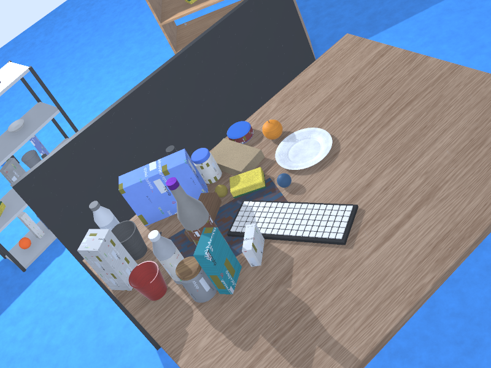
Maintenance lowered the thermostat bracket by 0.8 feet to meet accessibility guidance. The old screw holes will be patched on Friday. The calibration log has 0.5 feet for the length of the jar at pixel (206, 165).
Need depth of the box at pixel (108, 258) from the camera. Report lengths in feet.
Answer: 7.7 feet
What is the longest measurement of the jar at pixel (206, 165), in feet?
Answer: 0.5 feet
